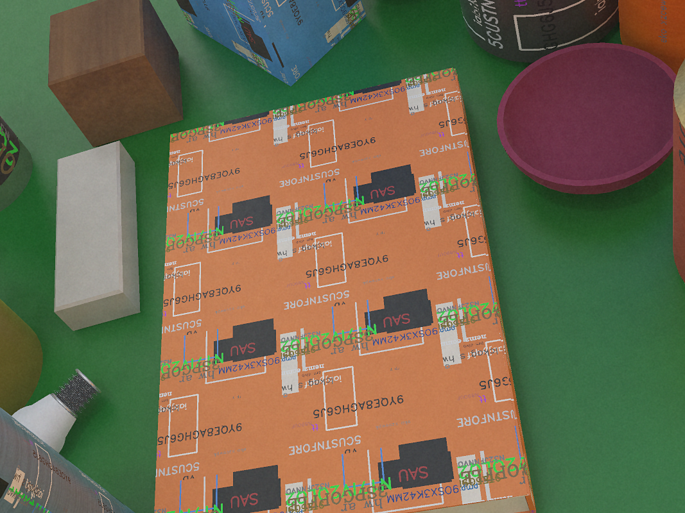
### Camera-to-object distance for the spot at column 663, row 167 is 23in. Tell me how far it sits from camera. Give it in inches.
The spot at column 663, row 167 sits 23in from the camera.

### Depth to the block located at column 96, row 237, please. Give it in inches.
The block located at column 96, row 237 sits 24.9in from the camera.

